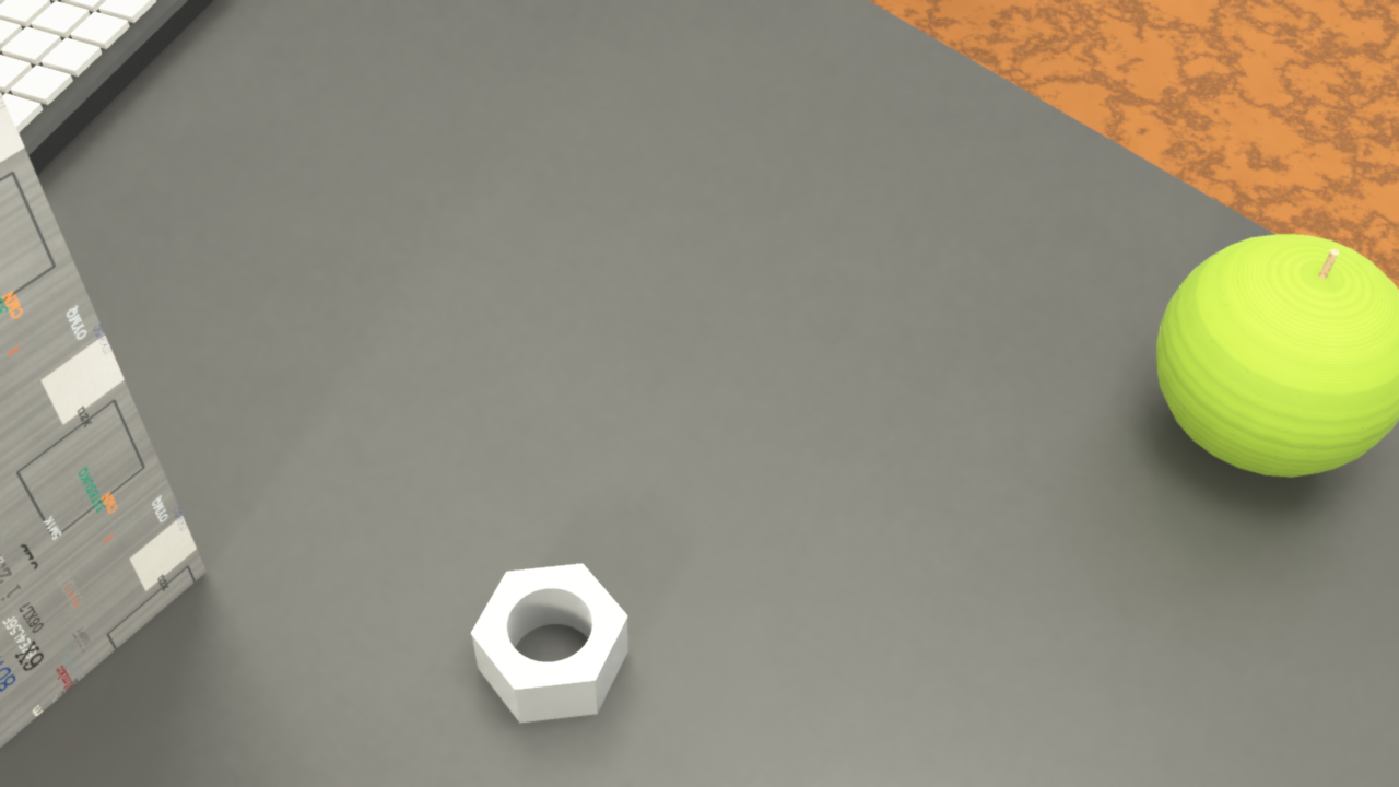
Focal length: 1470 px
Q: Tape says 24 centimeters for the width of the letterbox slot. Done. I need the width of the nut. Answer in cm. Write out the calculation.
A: Distance from the camera: about 41.7 cm
Edges: (475, 651), (626, 634)
Apparent span = sqrt((626 - 475)^2 + (651 - 634)^2) = 152 px
Physical span = distance from the camera * apparent span / focal length = 41.7 * 152 / 1470 = 4.3 cm
